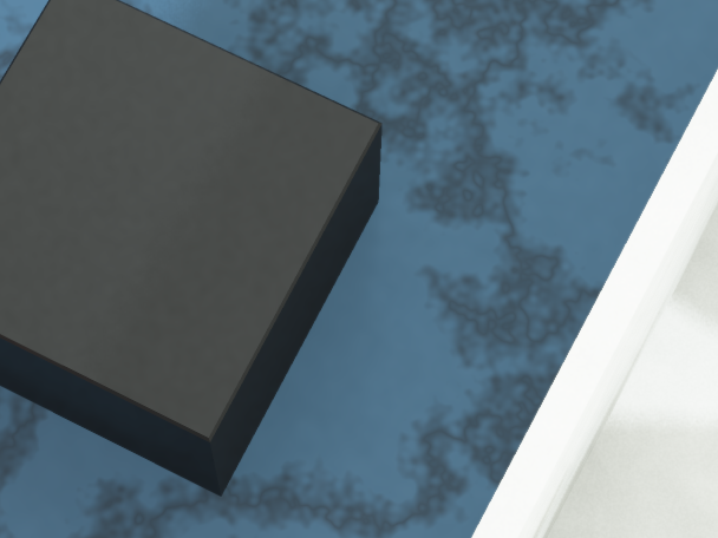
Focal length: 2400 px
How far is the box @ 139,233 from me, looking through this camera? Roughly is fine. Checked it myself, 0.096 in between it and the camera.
Roughly 26 in. The 0.096 in figure must have the wrong number or unit.
